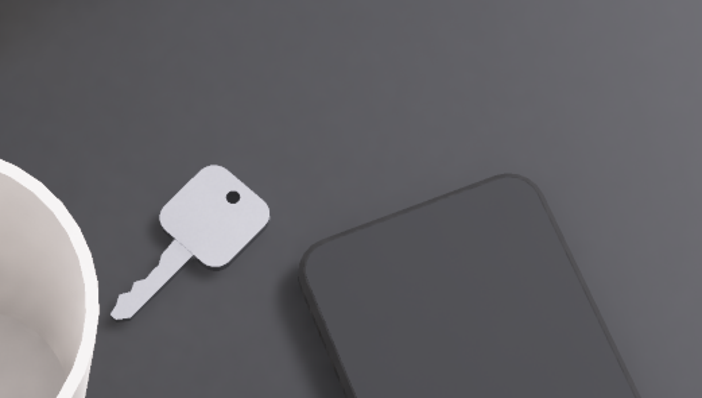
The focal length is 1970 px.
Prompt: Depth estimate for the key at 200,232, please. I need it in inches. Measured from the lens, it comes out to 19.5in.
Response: 19.5in.

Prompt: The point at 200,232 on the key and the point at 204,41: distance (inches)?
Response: Straight line: 2.2in.

